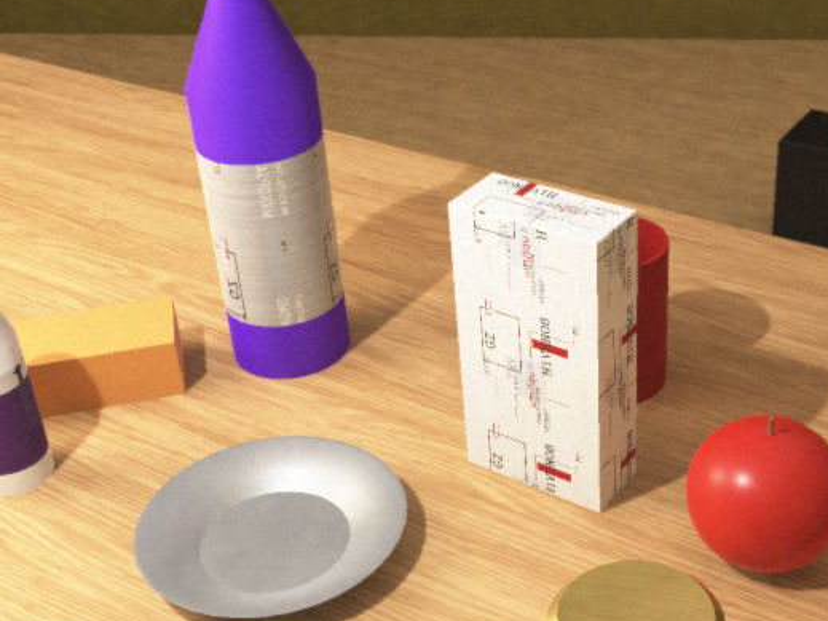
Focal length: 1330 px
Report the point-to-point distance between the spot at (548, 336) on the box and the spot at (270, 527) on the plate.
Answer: about 18.5 cm
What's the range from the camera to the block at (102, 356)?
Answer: about 80.6 cm
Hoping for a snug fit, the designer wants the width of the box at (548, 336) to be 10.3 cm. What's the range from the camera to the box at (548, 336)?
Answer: about 67.8 cm
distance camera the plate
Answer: about 71.6 cm
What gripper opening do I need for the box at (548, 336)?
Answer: about 9.5 cm
